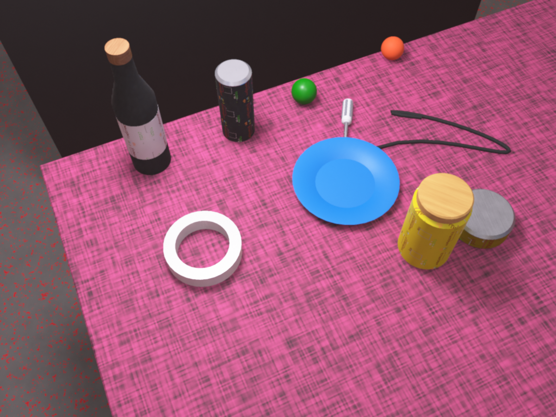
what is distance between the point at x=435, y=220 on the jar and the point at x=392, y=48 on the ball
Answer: 41.3 cm.
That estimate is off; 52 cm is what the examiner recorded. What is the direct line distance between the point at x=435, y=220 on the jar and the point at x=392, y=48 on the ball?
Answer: 52 cm.
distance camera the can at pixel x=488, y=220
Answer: 101.4 cm.
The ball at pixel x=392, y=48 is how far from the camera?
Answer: 125 cm.
